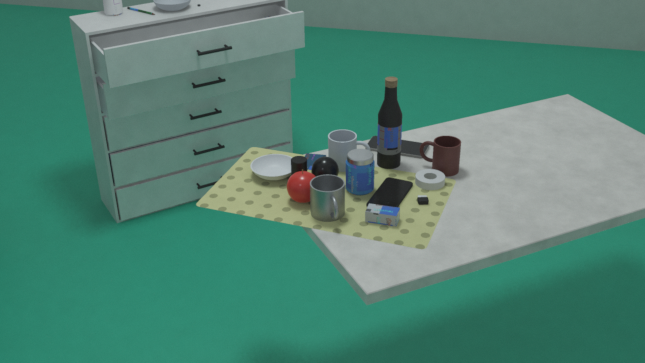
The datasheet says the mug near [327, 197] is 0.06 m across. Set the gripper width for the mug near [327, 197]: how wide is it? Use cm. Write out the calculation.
True size: about 6.0 cm (as stated)
So the width is 6.0 cm.
